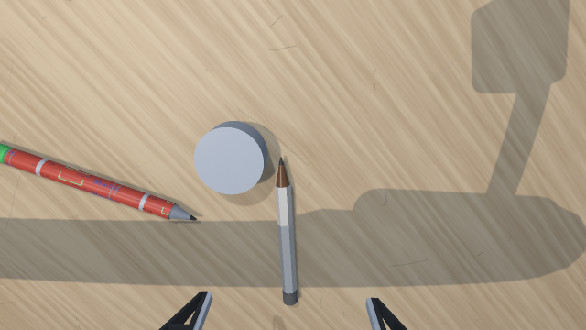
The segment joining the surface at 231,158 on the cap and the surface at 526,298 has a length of 8.8 in.
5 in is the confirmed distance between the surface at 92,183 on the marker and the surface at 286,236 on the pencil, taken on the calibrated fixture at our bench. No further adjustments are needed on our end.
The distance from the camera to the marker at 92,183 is 8.3 in.
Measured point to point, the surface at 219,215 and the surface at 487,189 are 6.8 in apart.
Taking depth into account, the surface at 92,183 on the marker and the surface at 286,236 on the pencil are 5 in apart.
